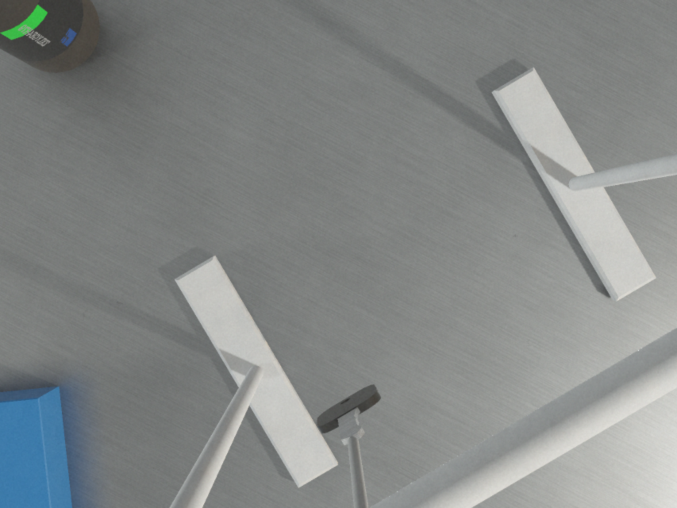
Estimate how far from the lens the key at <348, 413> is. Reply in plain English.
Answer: It's 0.281m away.
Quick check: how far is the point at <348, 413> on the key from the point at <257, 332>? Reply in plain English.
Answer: Just about 0.304m.
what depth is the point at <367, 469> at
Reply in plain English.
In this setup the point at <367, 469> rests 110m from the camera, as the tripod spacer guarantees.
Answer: About 0.594m, going by the photo. Is 110m a typo?
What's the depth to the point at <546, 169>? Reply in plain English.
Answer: Approximately 0.579m.
